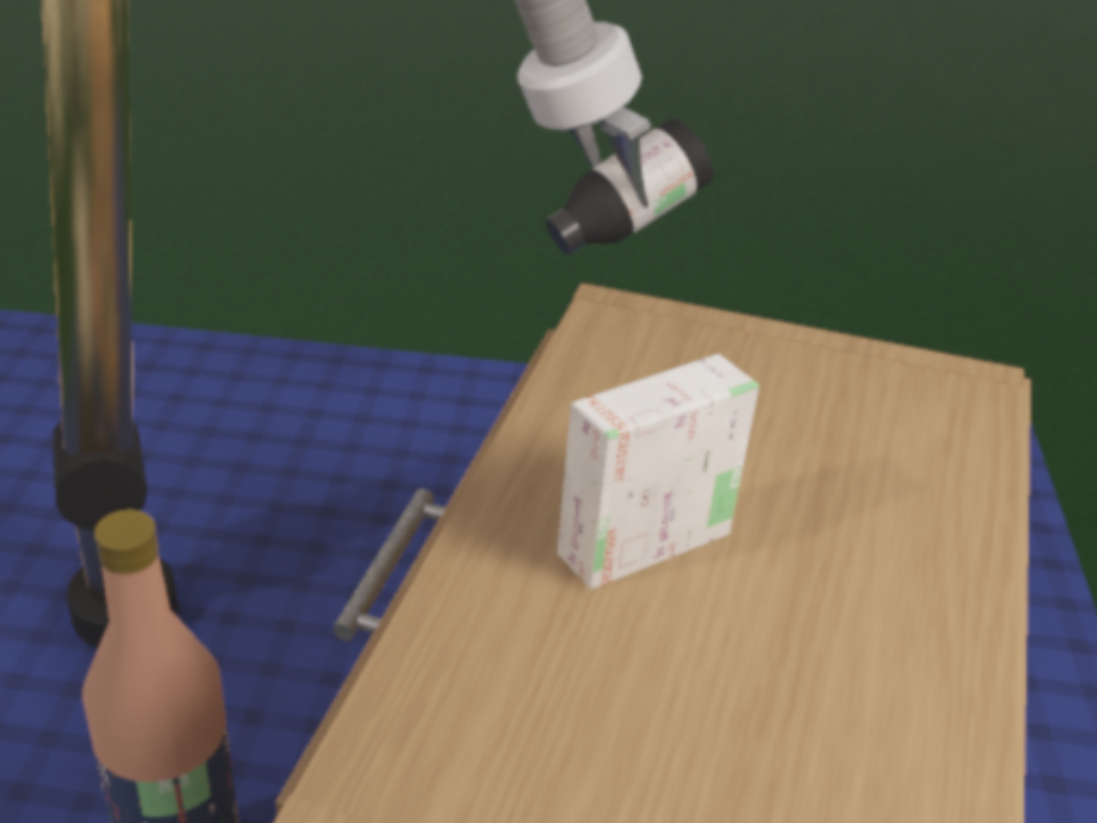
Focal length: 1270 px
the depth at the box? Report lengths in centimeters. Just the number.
53.3
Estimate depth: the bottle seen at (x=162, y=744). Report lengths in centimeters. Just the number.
68.4
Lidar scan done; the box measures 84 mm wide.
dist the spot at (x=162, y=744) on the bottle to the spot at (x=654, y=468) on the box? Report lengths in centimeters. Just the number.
31.9
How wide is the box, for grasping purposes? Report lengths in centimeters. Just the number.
8.4
